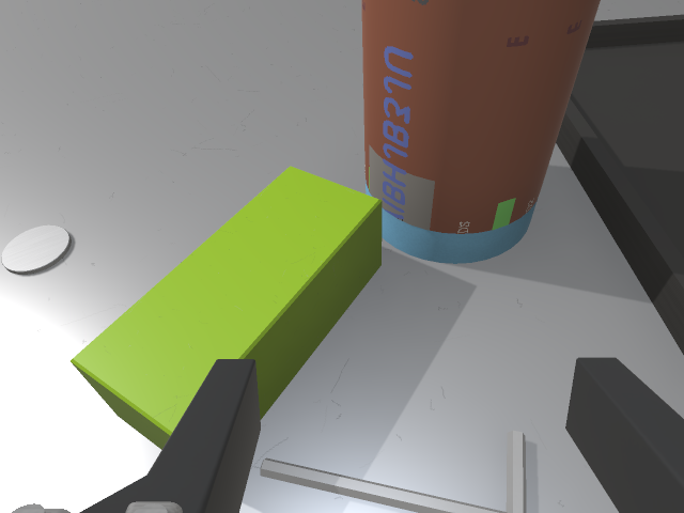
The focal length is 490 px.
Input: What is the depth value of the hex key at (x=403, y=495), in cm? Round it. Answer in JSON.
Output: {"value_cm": 12}
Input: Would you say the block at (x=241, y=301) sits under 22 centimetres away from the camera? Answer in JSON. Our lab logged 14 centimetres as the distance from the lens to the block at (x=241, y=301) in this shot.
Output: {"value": true}
